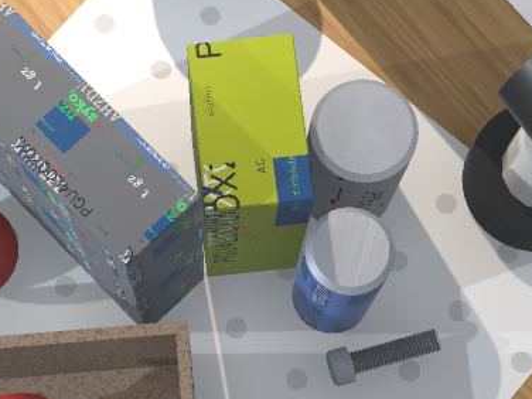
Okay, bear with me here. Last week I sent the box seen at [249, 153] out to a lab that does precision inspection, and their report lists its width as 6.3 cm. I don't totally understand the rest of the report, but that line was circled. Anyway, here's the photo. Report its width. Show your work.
Real span ~ 6.3 cm, as given
So the width is 6.3 cm.
